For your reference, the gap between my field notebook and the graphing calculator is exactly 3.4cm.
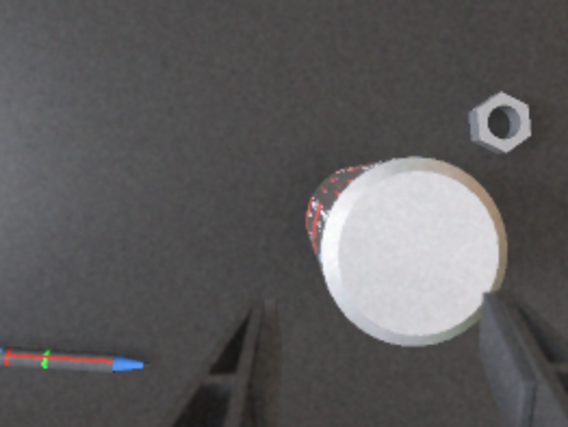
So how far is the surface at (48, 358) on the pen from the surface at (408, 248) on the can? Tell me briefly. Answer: About 20.1cm.
